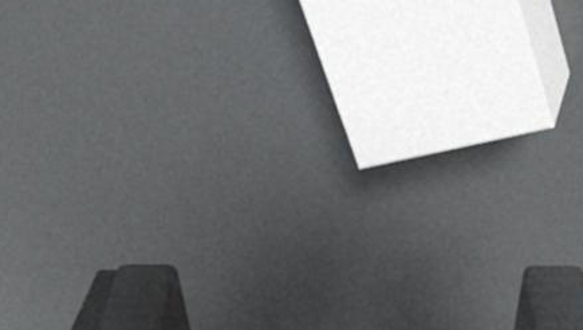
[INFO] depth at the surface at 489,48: 163 mm
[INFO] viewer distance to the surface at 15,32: 255 mm
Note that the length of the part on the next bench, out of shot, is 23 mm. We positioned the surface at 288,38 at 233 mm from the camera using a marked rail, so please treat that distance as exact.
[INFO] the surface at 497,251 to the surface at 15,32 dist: 158 mm
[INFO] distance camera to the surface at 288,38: 233 mm
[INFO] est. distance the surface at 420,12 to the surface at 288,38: 66 mm
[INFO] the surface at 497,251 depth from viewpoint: 234 mm
